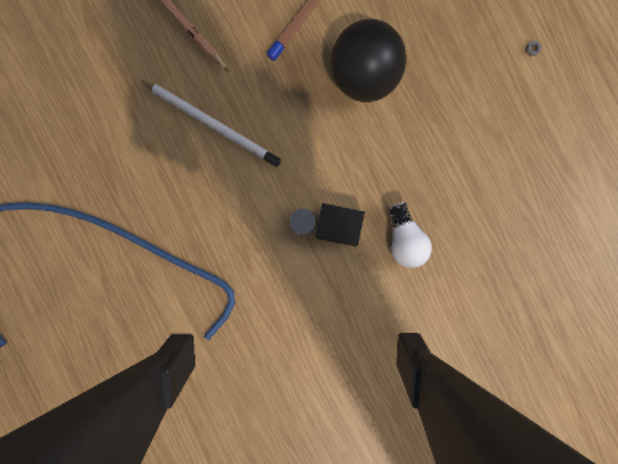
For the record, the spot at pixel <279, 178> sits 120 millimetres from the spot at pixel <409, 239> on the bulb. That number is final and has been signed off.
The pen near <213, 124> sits 380 millimetres from the camera.
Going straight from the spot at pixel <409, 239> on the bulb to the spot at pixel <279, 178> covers 120 millimetres.
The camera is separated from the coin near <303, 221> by 374 millimetres.
